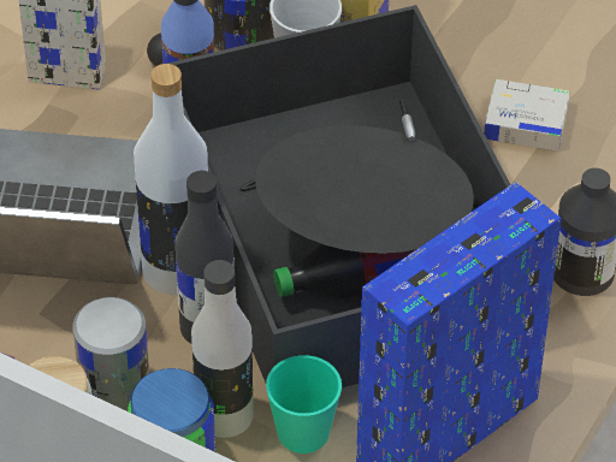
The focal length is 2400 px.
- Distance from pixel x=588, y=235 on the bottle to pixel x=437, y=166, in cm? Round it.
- 19 centimeters.
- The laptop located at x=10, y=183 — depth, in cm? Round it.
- 268 centimeters.
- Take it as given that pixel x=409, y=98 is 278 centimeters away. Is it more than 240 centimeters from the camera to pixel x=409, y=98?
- Yep.
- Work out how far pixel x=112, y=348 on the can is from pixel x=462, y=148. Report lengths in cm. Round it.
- 49 centimeters.
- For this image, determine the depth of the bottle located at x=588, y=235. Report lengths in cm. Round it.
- 252 centimeters.
